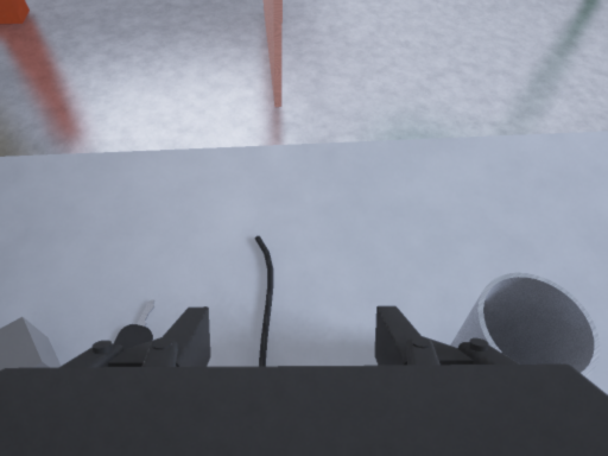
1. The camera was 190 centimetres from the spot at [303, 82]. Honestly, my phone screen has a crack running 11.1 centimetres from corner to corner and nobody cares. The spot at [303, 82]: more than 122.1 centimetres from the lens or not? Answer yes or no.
Yes.
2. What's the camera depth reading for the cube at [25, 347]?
Depth: 28 centimetres.
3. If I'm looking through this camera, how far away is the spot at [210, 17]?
219.7 centimetres from the camera.
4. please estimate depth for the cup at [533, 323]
It's 27.6 centimetres away.
